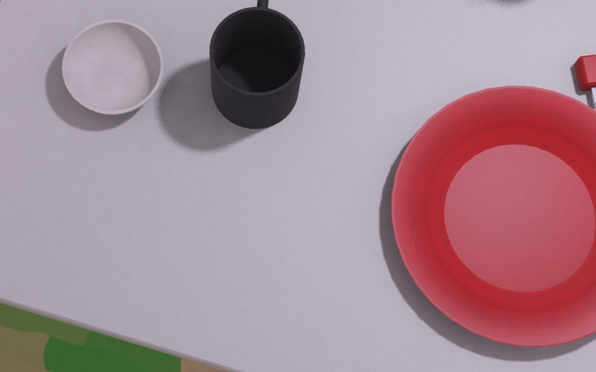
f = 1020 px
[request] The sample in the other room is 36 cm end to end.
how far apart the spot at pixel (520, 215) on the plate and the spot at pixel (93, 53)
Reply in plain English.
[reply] About 43.8 cm.
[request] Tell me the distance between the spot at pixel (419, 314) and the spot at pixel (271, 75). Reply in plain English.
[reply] 26.9 cm or so.
